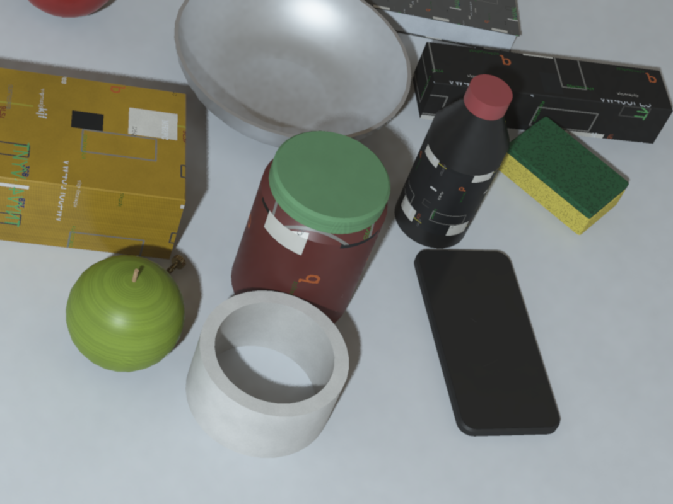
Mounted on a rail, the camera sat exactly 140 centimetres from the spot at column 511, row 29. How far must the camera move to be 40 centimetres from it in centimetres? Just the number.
100
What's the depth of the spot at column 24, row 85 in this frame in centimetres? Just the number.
113.3
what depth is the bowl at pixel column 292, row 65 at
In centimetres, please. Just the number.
132.1
